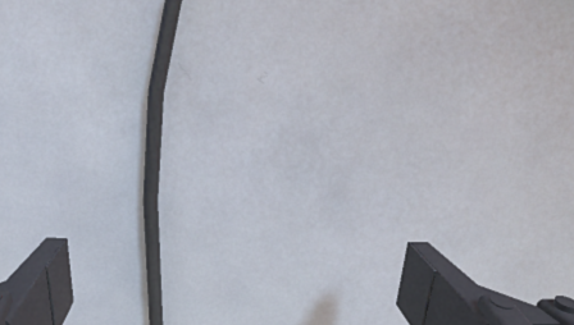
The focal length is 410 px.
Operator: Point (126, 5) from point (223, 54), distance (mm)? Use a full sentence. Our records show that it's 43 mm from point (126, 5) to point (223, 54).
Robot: The Euclidean distance from point (126, 5) to point (223, 54) measures 43 millimeters.
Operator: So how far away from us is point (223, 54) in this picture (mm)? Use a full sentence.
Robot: The camera is separated from point (223, 54) by 164 millimeters.
